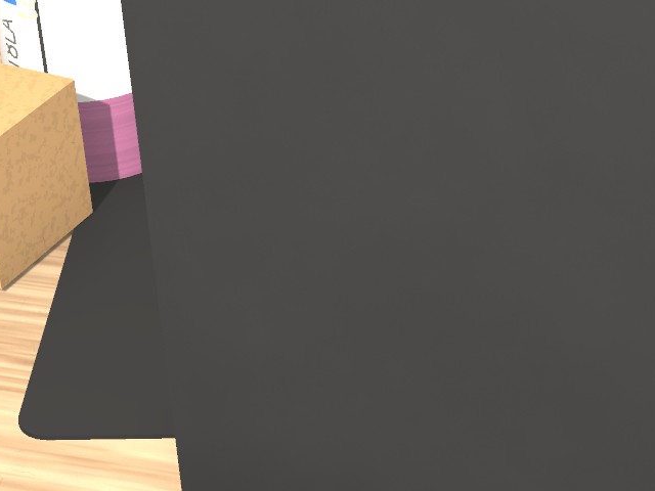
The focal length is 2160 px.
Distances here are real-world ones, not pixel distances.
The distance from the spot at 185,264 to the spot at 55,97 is 209 millimeters.
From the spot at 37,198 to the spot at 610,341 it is 317 millimeters.
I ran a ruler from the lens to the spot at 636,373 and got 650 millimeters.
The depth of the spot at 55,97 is 882 millimeters.
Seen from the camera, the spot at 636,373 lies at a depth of 650 millimeters.
